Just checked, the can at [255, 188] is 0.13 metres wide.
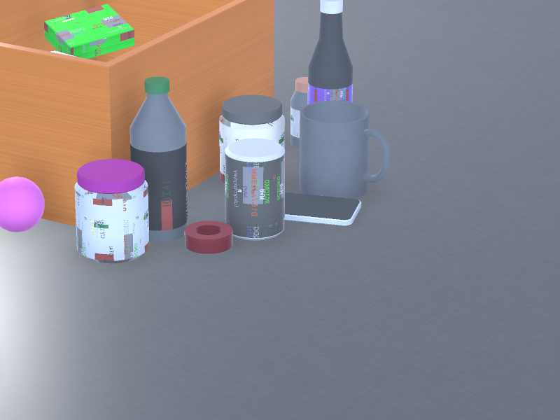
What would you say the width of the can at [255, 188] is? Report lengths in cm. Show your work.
Physical size = 13.0 cm (from the question)
No estimate is needed, so the answer is 13.0 cm.
